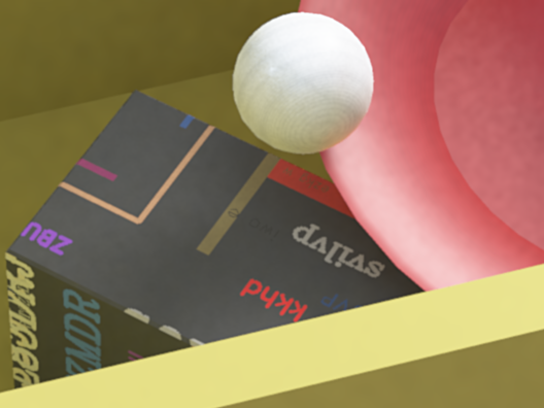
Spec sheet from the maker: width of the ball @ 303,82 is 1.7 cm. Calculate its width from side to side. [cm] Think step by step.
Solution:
True size ≈ 1.7 cm (from the question)
There's nothing to calculate: the width is 1.7 cm.
